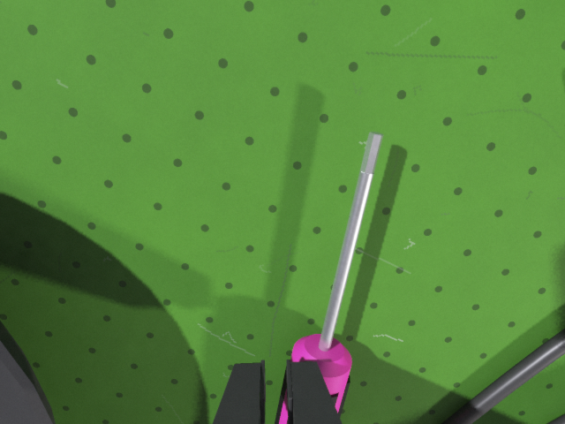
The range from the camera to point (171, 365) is 15 centimeters.
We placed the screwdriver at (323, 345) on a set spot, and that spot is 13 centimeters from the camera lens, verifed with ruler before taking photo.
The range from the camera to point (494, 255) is 13 centimeters.
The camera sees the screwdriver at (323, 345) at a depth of 13 centimeters.
